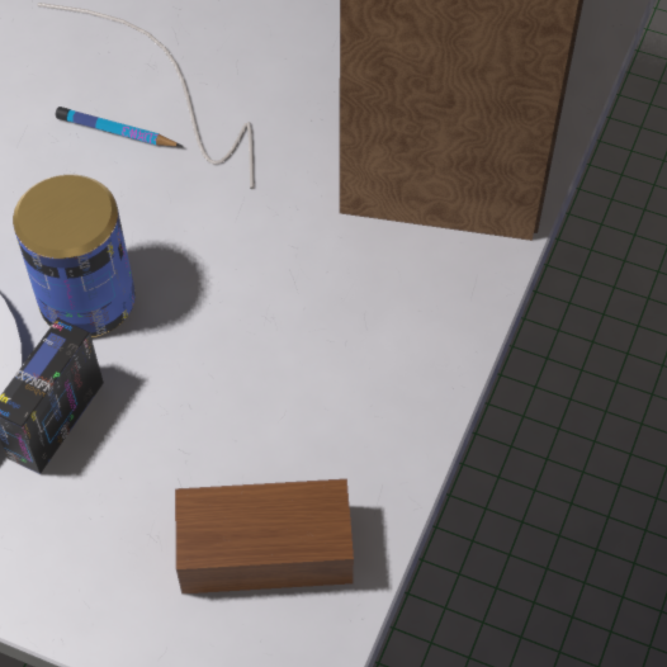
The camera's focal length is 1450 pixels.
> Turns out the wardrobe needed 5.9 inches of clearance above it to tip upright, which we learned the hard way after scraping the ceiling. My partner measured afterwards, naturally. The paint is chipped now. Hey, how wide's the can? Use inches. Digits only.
2.8
